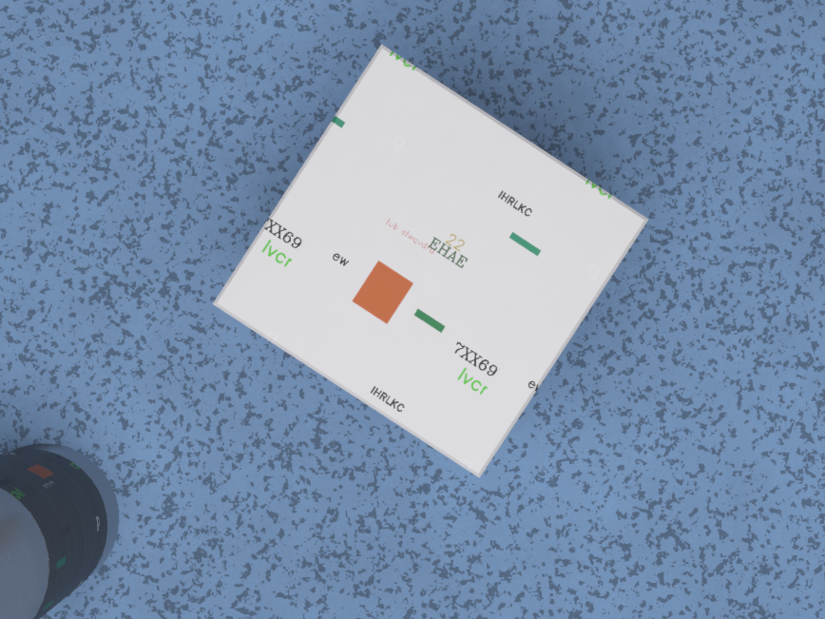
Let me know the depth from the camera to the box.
0.322 m.

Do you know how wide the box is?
0.072 m.

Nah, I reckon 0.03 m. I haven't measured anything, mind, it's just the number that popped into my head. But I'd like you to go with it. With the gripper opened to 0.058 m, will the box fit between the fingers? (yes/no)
No.

